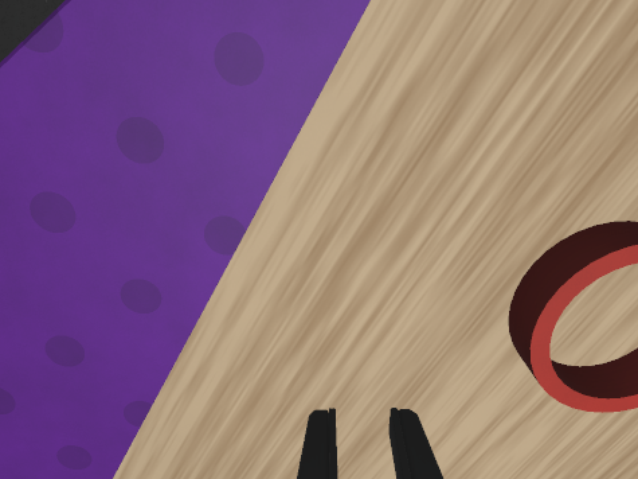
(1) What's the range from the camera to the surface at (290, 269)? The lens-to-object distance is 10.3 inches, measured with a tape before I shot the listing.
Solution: 10.3 inches
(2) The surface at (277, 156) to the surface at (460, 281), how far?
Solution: 5.3 inches
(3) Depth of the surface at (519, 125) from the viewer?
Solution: 9 inches
